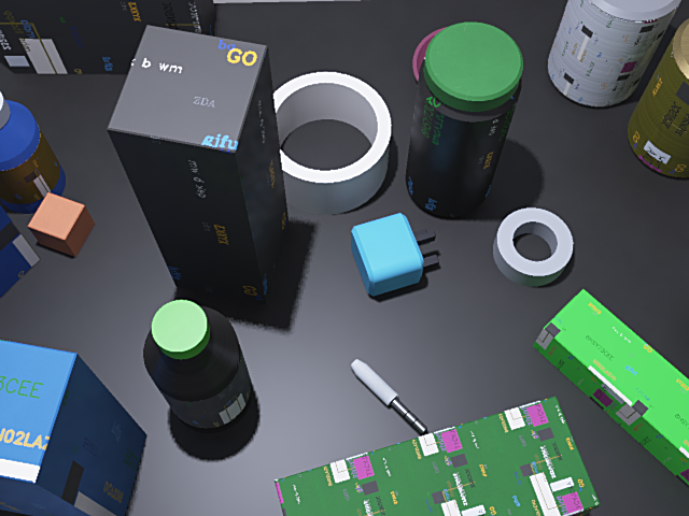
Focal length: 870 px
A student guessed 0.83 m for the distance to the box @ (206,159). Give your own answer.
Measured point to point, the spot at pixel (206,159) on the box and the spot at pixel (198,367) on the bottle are 0.12 m apart.
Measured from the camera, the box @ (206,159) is 0.45 m away.
